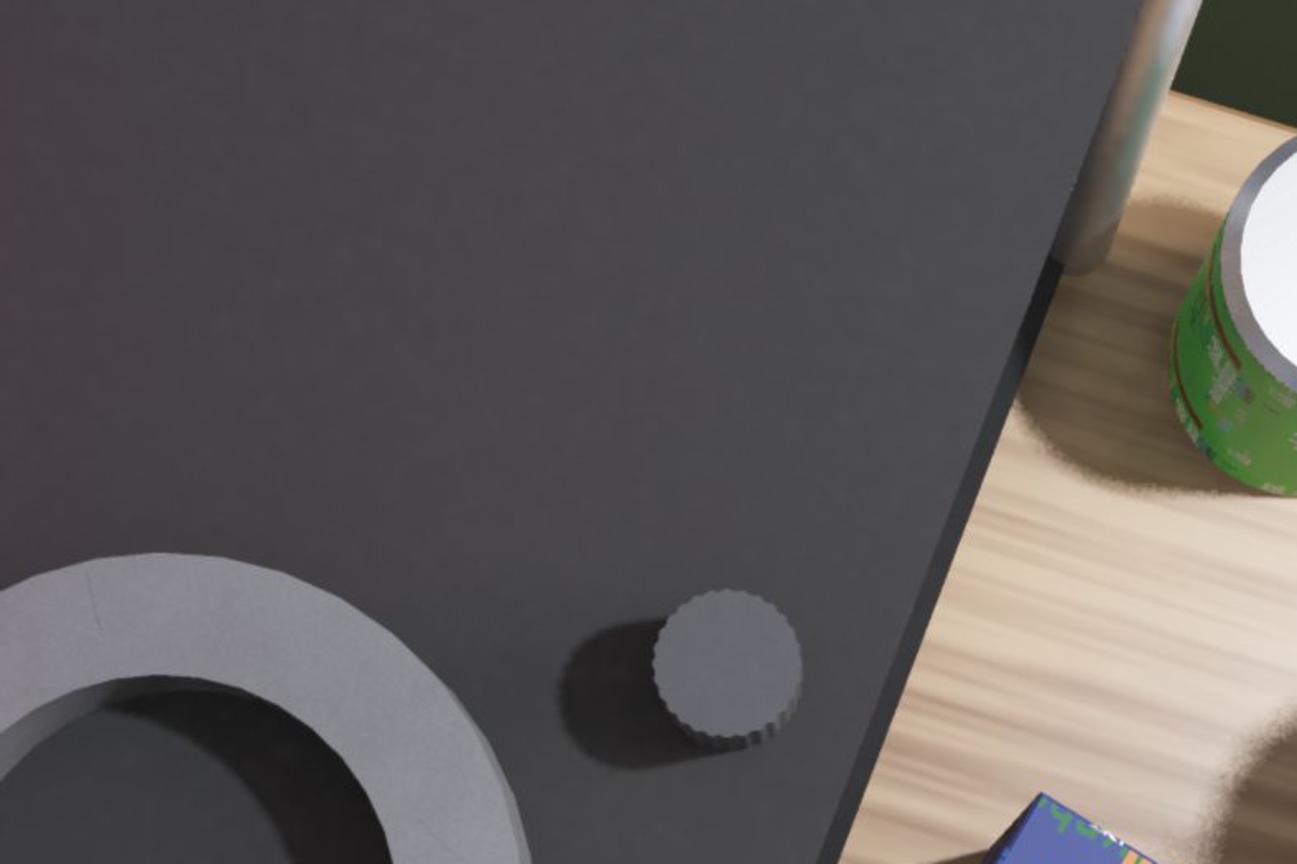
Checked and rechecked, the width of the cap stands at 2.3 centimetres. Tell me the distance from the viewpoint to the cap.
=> 53.7 centimetres
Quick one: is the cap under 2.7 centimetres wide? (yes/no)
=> yes
